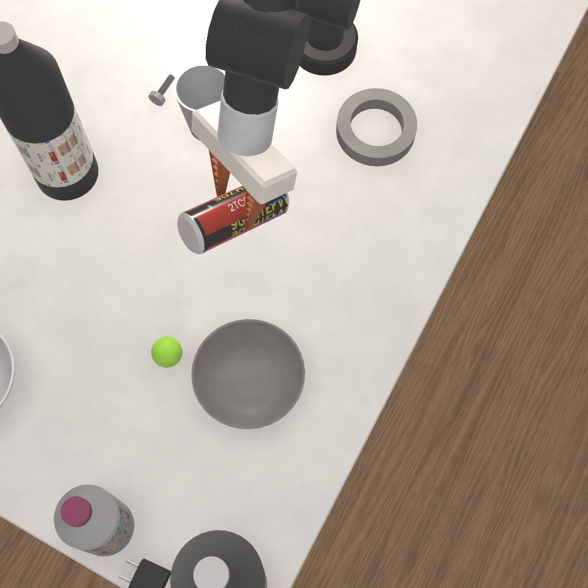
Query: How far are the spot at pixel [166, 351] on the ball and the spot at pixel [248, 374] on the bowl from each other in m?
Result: around 0.109 m
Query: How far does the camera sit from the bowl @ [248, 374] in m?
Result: around 1.117 m
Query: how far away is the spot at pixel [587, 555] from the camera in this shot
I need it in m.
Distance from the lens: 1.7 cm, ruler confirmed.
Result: It looks closer to 1.7 m, so I'd double-check that 1.7 cm.
